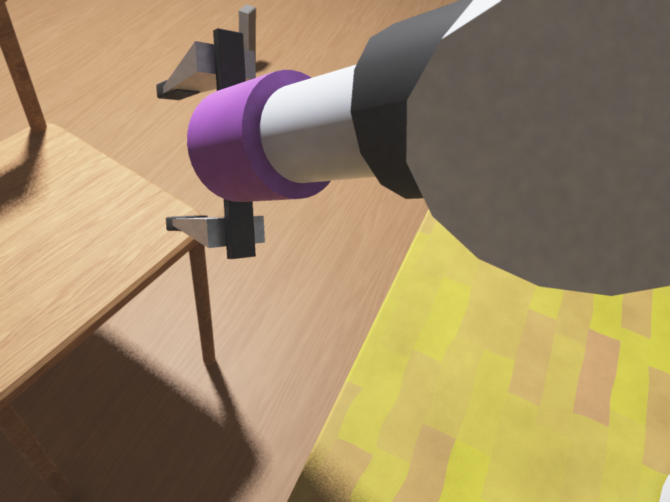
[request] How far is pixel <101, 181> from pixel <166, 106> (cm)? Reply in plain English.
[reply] It's about 96.4 cm.
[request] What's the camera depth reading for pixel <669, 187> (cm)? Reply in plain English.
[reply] Close to 12.5 cm.
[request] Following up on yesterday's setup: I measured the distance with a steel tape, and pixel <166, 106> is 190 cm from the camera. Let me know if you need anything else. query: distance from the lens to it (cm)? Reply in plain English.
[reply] That's given as 190 cm.
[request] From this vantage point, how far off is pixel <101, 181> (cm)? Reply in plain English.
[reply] Depth: 99.9 cm.
